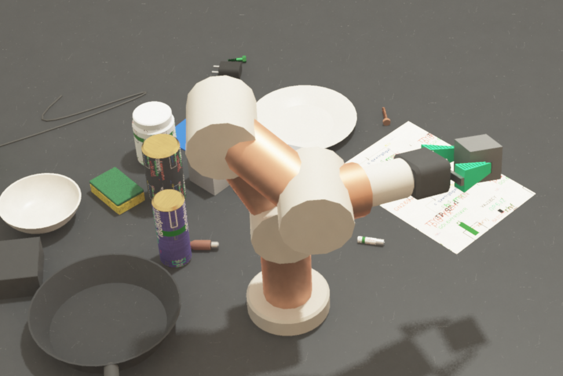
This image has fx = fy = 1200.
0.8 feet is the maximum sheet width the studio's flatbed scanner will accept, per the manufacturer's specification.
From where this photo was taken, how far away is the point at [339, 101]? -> Around 7.5 feet.
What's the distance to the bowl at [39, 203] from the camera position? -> Around 7 feet.
